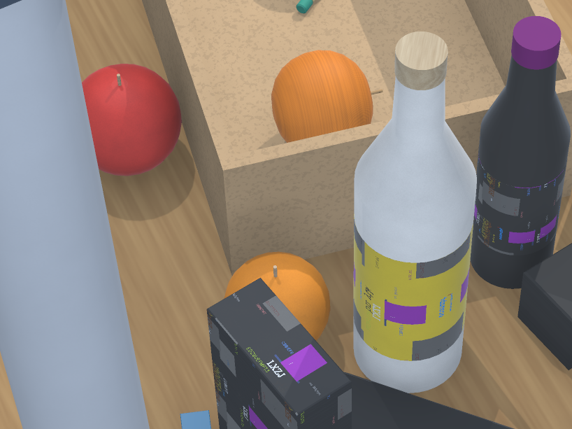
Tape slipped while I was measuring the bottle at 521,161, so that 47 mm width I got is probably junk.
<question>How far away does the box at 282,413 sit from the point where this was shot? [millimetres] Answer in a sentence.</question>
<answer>The camera depth at the box at 282,413 is 1080 mm.</answer>
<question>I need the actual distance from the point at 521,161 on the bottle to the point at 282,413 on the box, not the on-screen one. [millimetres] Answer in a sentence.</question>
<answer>Taking depth into account, the point at 521,161 on the bottle and the point at 282,413 on the box are 252 mm apart.</answer>
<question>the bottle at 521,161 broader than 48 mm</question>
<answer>Yes.</answer>
